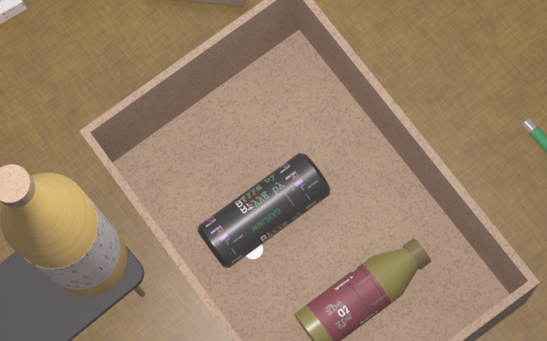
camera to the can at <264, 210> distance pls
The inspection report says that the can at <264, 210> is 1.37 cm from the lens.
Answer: 1.37 cm can't be right. It looks like about 1.37 m.
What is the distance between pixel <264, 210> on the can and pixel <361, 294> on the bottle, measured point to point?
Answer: Roughly 0.13 m.
